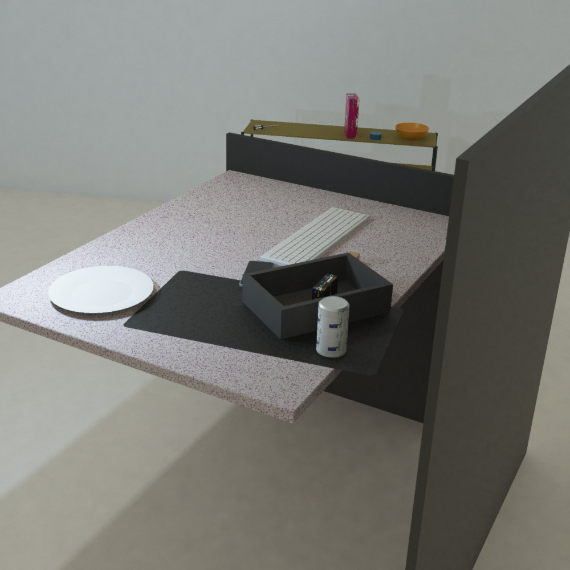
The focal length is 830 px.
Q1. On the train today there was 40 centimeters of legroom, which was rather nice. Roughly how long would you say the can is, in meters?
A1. about 0.13 m

